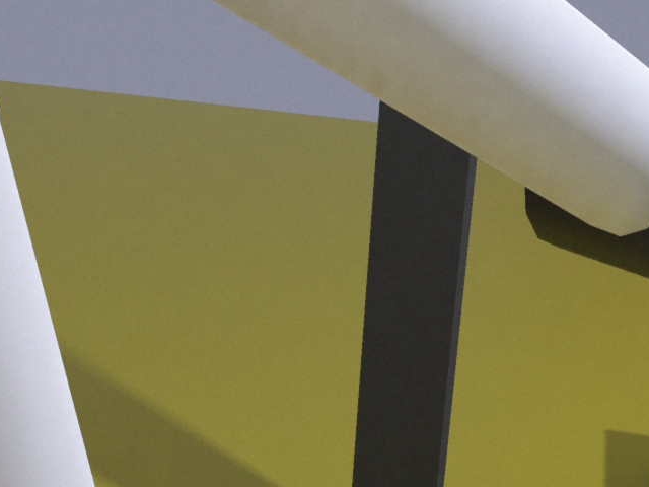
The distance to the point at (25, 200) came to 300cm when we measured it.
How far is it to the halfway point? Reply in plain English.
That comes to 150cm.
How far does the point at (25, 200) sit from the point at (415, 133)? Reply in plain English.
From the point at (415, 133) to the point at (25, 200) it is 186.8cm.
